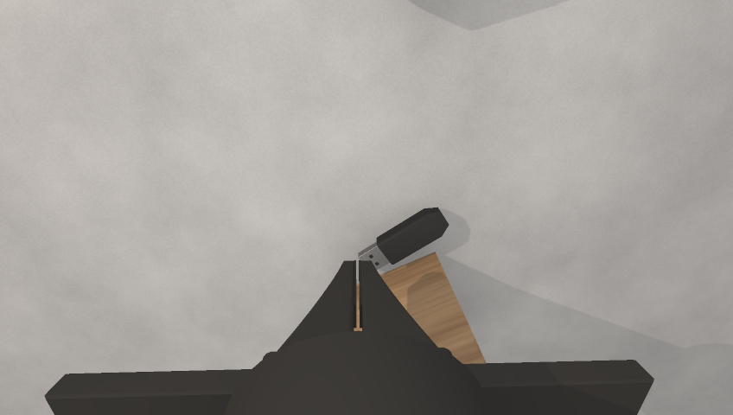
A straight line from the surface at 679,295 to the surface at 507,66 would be 17.6 cm long.
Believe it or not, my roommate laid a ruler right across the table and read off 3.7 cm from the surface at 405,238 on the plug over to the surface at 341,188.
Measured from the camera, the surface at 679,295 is 17.2 cm away.
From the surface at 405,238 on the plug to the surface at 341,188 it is 3.7 cm.
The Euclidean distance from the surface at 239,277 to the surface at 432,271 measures 9.5 cm.
